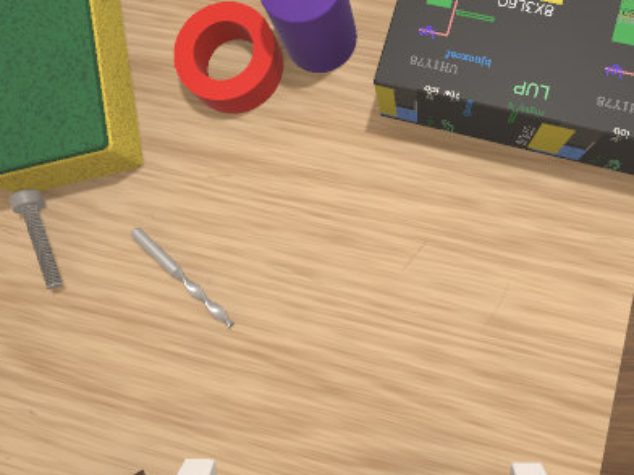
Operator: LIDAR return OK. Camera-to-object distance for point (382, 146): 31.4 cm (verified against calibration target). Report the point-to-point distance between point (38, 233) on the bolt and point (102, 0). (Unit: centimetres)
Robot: 14.5 cm.
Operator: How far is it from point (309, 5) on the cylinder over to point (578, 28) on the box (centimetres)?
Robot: 13.3 cm.
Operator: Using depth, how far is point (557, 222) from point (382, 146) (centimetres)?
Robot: 10.9 cm.
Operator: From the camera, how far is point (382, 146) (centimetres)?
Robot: 31.4 cm.
